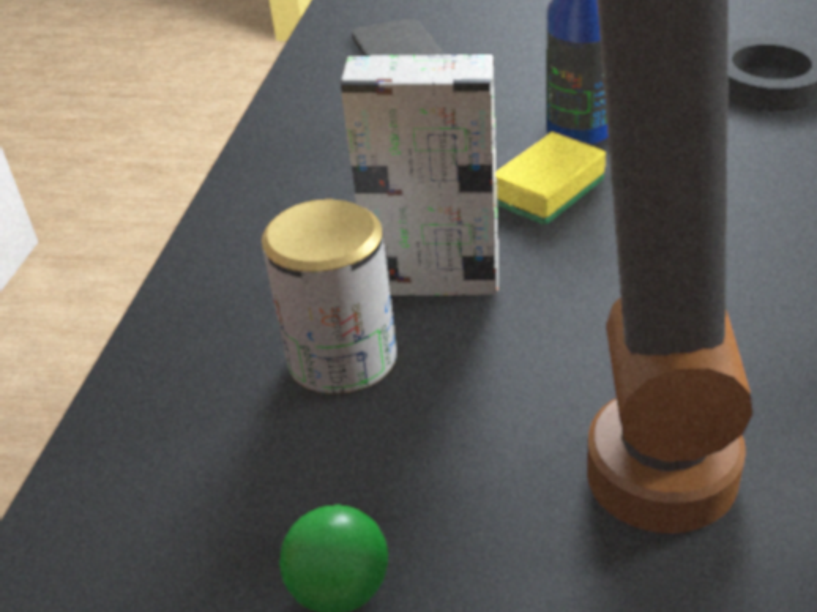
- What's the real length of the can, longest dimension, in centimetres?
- 12.5 centimetres
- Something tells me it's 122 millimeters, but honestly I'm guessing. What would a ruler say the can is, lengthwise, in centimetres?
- 12.5 centimetres
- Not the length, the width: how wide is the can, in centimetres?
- 7.1 centimetres
